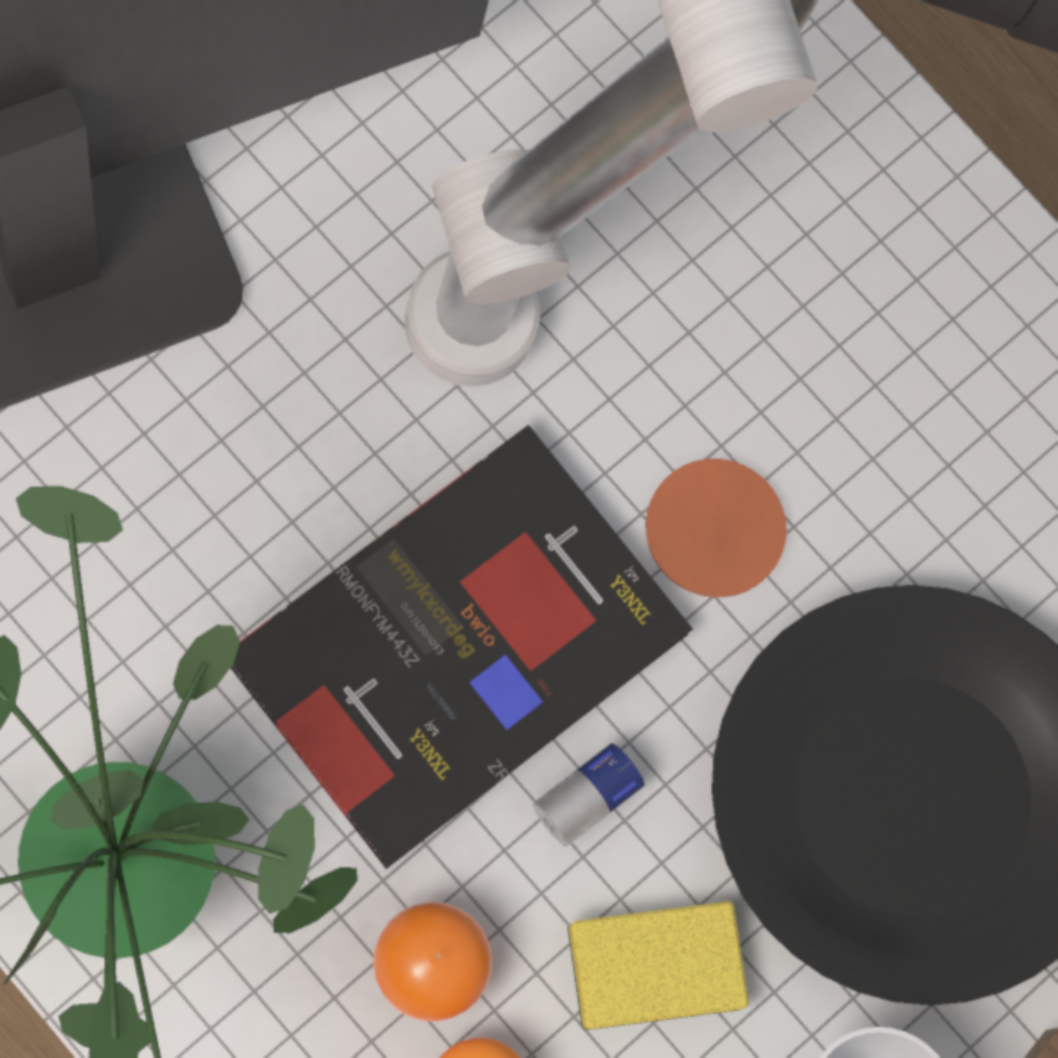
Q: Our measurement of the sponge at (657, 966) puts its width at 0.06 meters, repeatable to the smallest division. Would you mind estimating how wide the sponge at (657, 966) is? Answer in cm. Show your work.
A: Physical span ≈ 6.0 cm (your figure)
No estimate is needed, so the answer is 6.0 cm.
